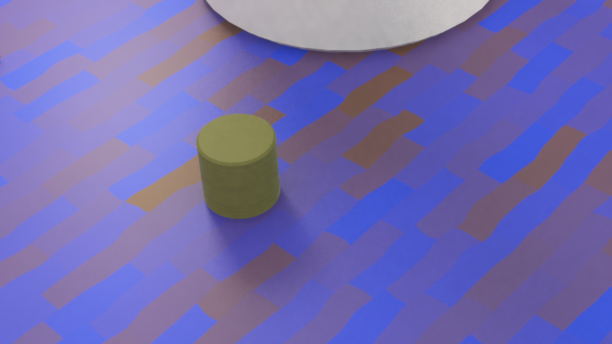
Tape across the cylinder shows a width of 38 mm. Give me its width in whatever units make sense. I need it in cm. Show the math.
Physical span = 3.8 cm, as given
There's nothing to calculate: the width is 3.8 cm.
